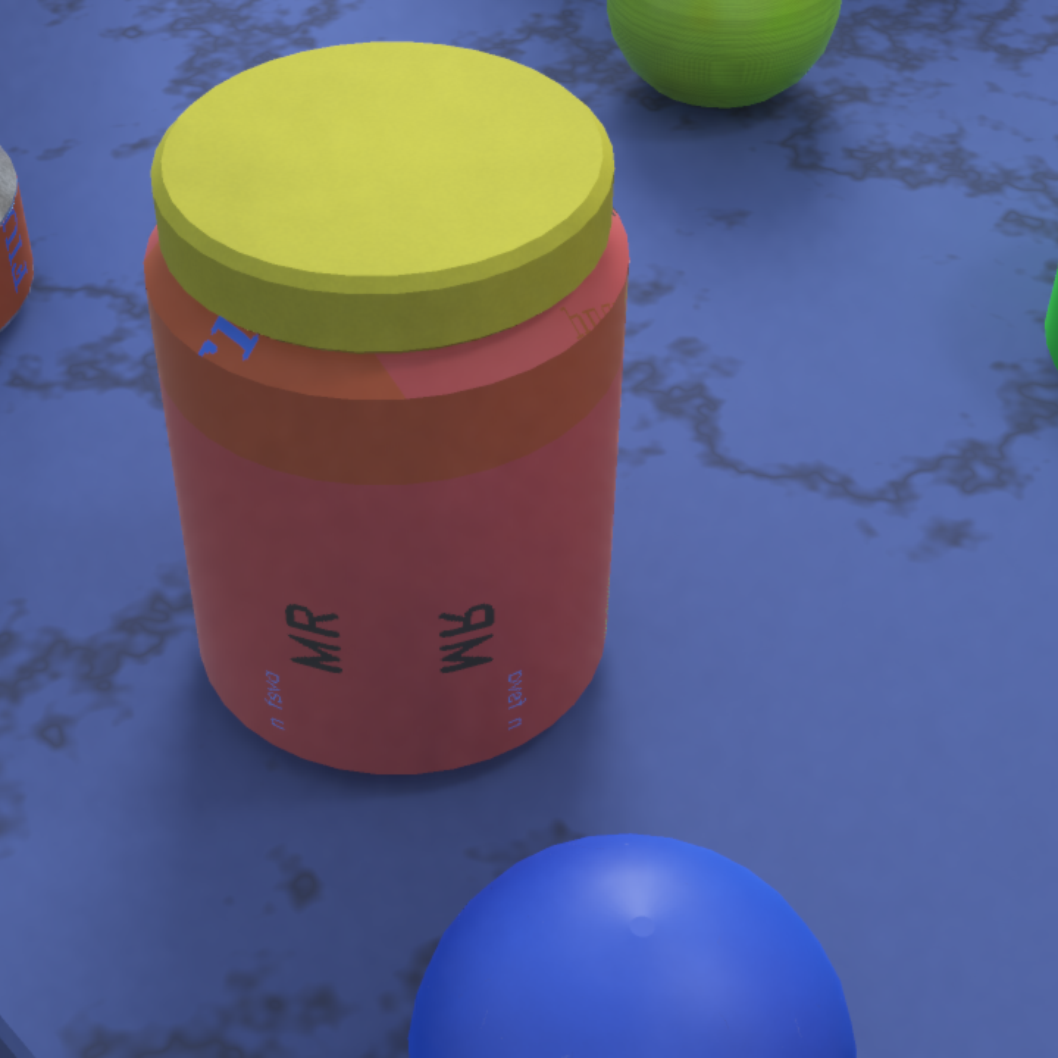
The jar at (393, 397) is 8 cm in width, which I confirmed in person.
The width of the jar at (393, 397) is 8 cm.
